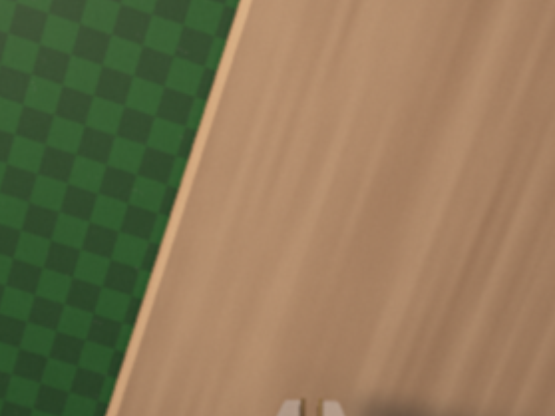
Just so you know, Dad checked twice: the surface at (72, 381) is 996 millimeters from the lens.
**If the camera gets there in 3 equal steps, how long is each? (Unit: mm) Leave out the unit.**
332

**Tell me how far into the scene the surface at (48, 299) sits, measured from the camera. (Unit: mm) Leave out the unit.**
953

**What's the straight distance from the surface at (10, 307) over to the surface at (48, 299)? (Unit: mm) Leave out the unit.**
60

